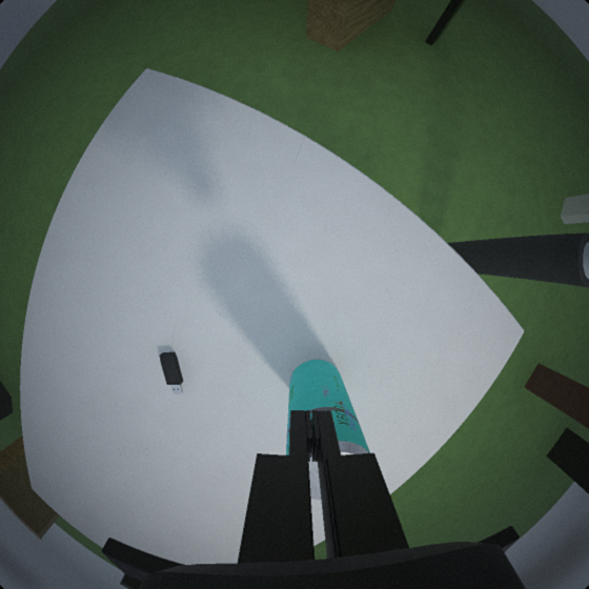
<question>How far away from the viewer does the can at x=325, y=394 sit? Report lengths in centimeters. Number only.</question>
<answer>17.5</answer>
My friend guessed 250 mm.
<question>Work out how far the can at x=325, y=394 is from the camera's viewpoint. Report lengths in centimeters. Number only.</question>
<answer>17.5</answer>
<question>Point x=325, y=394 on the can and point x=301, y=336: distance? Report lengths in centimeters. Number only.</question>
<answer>8.1</answer>
